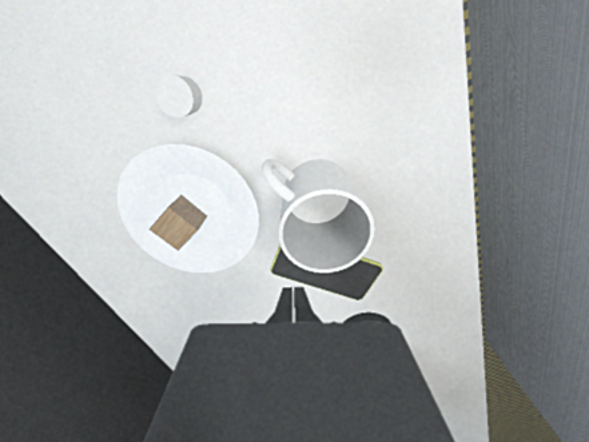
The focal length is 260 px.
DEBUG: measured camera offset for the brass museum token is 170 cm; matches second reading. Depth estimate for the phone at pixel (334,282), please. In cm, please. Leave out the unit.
38
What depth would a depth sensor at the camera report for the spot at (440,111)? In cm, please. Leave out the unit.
29
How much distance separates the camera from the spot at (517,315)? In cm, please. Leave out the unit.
97
